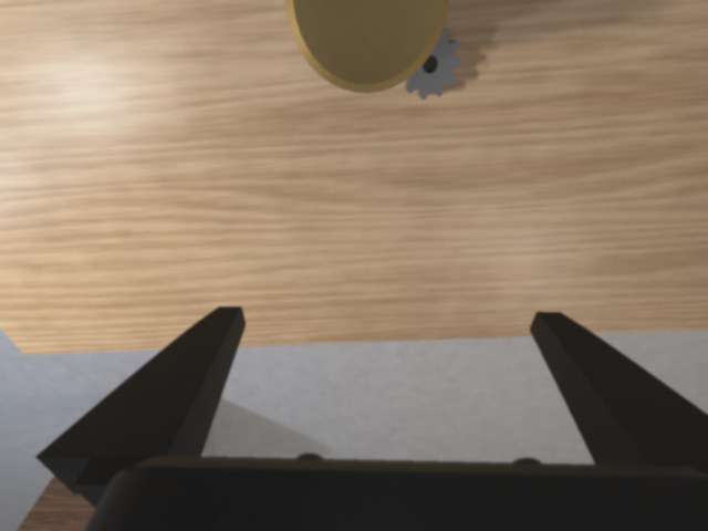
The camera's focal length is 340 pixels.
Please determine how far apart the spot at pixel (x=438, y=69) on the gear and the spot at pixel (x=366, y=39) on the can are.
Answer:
0.12m
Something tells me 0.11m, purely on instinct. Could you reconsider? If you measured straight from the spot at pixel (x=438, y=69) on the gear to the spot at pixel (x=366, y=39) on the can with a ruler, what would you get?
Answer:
0.12m
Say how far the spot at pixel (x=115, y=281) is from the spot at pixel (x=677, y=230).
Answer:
0.572m
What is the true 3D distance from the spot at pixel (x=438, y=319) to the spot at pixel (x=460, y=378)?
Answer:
1.34m
